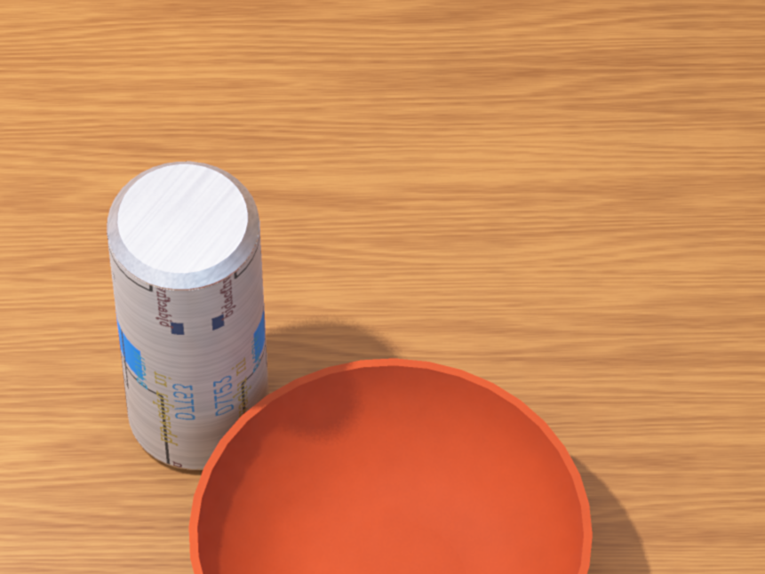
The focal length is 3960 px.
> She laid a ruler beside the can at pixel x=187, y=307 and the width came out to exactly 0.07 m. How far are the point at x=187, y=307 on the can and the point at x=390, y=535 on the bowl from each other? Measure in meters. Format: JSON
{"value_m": 0.18}
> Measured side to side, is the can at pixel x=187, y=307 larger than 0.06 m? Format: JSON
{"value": true}
